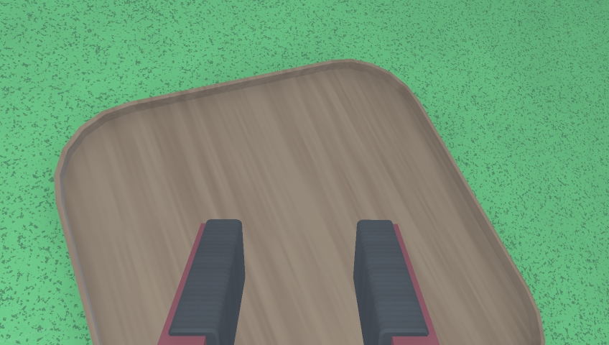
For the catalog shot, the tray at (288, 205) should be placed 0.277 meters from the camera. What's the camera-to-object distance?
The camera is 0.254 meters from the tray at (288, 205).
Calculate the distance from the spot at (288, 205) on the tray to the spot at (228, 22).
My estimate is 0.136 meters.
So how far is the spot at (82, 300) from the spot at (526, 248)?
I'd say 0.257 meters.
